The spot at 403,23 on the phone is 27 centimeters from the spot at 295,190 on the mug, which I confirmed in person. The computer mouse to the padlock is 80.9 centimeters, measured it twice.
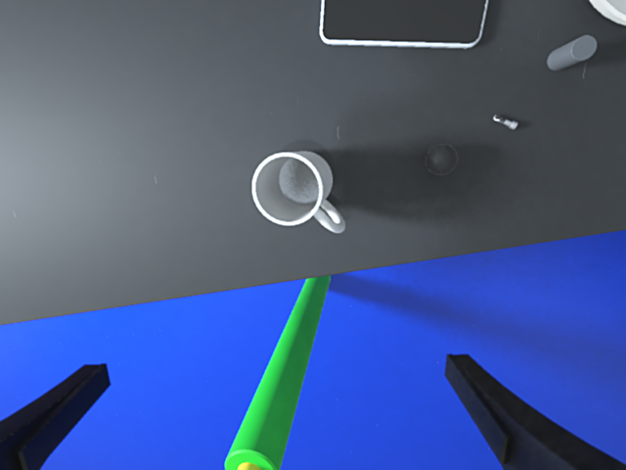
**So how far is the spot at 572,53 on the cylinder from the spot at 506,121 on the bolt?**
Straight line: 9.3 centimeters.

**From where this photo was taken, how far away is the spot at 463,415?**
It's 173.6 centimeters away.

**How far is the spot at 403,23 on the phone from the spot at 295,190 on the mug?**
According to the information above, 27 centimeters.

